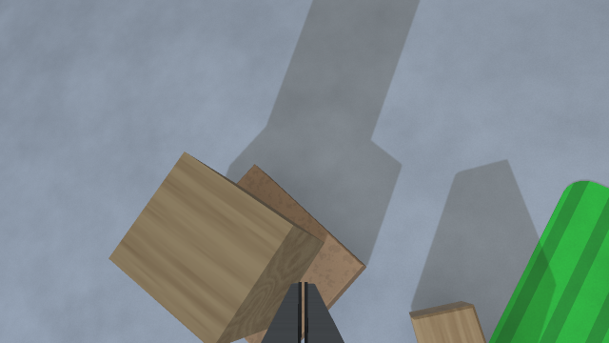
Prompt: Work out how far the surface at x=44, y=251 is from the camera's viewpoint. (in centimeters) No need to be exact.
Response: Estimated at 32 centimetres.

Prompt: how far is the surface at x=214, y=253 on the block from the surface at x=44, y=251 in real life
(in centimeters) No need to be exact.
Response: Roughly 23 centimetres in a straight line.

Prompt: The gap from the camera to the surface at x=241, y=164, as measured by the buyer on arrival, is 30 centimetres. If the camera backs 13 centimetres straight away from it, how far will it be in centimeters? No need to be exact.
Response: It works out to 43 centimetres.

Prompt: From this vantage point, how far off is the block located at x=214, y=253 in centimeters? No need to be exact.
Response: The depth is 17 centimetres.

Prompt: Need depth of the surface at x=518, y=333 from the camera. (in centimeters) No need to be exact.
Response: The depth is 23 centimetres.

